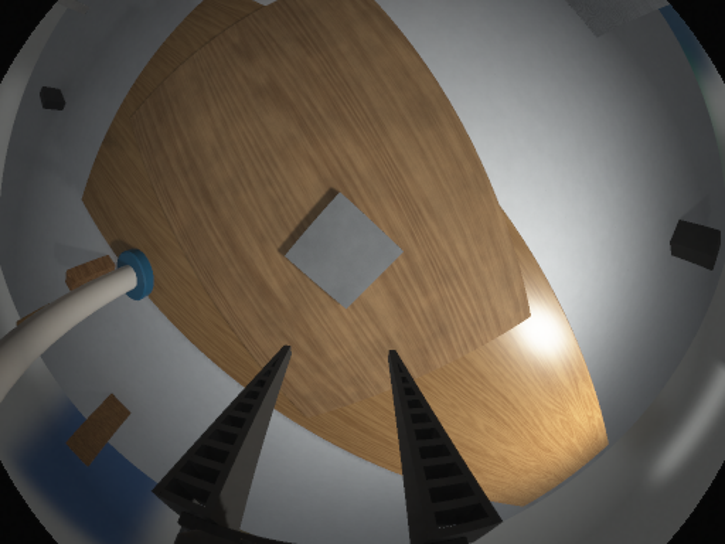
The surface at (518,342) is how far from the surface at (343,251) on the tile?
approximately 12.8 inches

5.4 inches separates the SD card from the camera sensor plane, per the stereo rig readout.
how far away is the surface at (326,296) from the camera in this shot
approximately 13.1 inches

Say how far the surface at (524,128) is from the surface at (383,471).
approximately 82.9 inches

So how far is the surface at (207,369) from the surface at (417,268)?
approximately 51.4 inches

